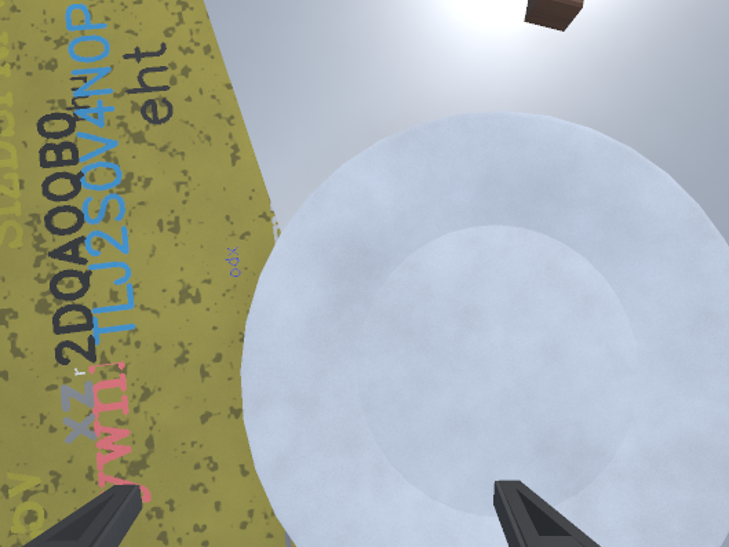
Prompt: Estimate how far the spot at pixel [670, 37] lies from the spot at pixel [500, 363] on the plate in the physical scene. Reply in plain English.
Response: approx 21.8 centimetres

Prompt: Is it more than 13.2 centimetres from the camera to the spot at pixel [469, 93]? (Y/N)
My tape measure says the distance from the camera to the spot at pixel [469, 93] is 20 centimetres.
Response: Y

